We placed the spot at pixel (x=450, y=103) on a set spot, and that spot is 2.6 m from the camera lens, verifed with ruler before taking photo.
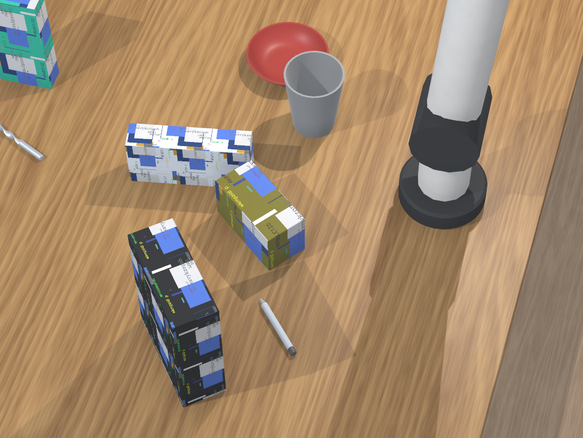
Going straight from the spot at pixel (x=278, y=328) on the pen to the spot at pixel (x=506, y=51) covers 0.8 m.
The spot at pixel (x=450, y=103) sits 2.6 m from the camera.
